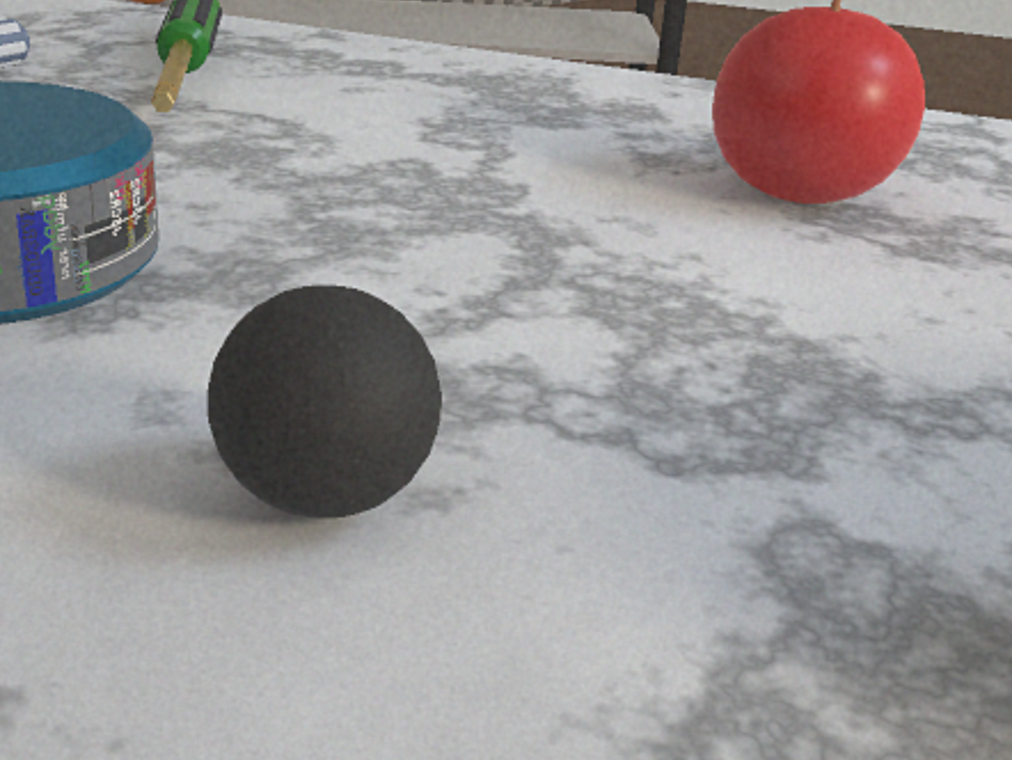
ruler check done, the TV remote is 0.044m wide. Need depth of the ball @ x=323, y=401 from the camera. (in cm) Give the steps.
Physical span ≈ 3.8 cm
Edges: (209, 402), (440, 402)
Apparent span = 440 − 209 = 231 px
Focal length ≈ 1250 px
Distance = focal length × physical span ÷ apparent span = 1250 × 3.8 ÷ 231 = 20.6 cm
